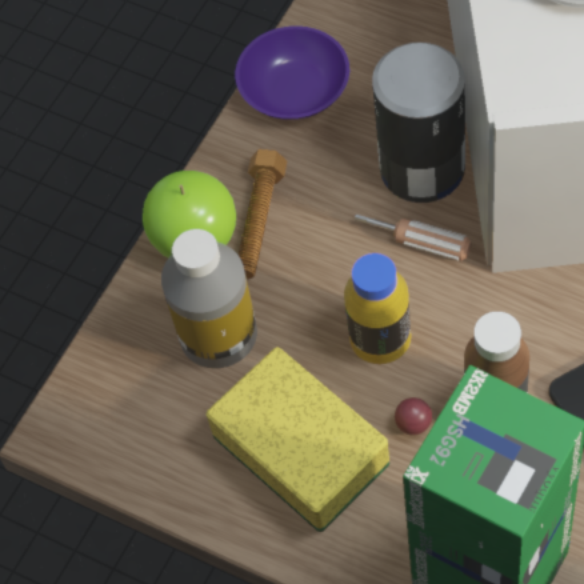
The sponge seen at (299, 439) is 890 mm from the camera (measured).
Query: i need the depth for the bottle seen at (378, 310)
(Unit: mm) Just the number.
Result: 894
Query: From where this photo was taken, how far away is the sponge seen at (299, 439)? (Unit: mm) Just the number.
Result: 890
